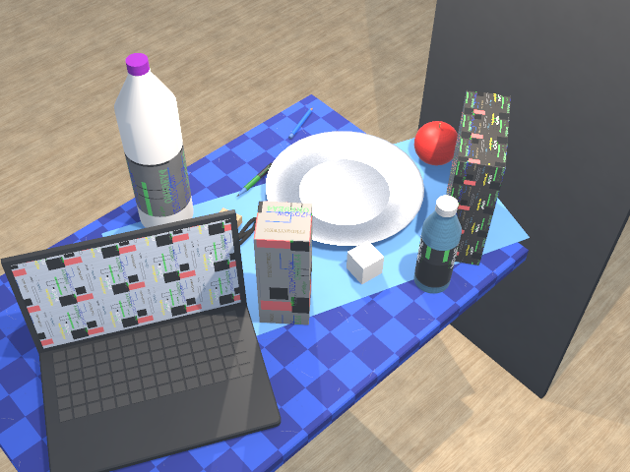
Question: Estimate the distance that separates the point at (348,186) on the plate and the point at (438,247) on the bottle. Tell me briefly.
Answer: Around 27.1 centimeters, point to point.

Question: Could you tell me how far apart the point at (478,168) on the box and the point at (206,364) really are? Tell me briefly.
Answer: Looks like 46.6 centimeters.

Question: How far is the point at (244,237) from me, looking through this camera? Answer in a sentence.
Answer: It's 127.9 centimeters away.

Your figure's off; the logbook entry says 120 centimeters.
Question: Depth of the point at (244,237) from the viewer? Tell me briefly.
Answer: 120 centimeters from the camera.

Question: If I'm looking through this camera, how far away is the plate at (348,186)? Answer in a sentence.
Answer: That's 127.4 centimeters.

